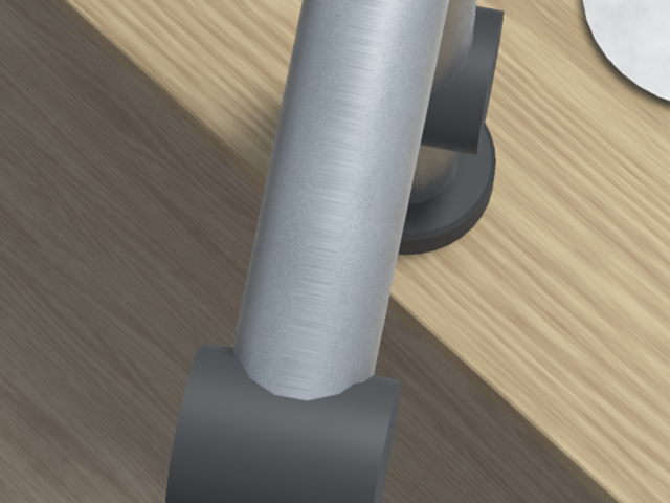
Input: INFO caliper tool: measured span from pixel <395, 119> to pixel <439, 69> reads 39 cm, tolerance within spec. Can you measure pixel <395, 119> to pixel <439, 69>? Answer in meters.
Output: 0.39 m
